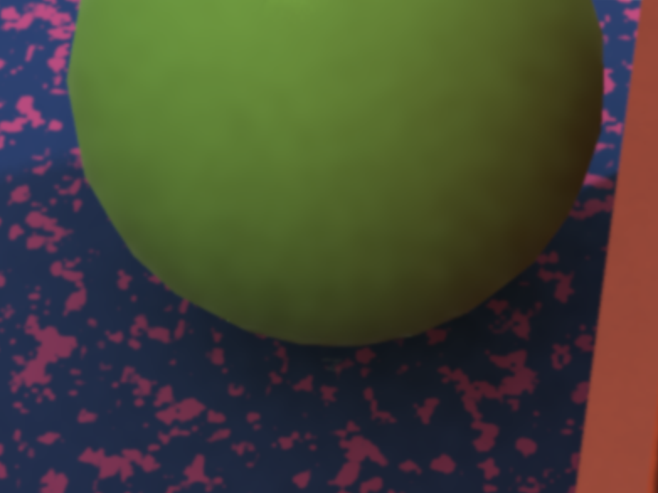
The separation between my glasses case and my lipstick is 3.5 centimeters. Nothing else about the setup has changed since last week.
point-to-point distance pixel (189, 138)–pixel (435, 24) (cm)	3.8
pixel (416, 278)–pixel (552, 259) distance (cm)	5.5
